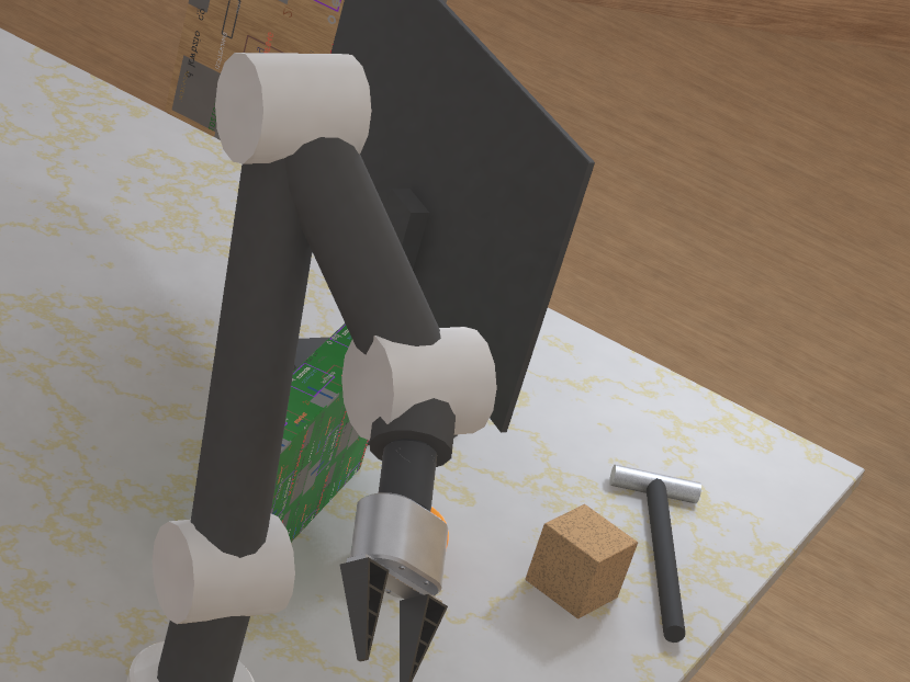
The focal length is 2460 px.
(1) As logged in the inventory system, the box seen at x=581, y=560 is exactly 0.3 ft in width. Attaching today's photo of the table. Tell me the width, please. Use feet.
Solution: The answer is 0.3 ft.
